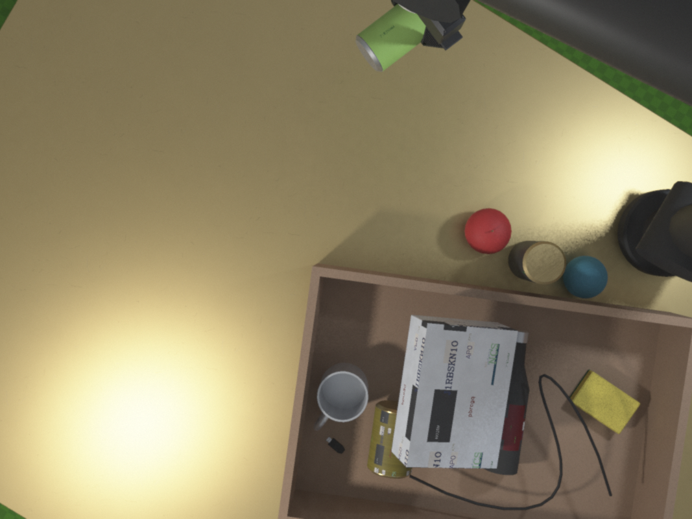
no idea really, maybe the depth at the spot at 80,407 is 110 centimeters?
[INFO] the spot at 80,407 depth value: 122.2 centimeters
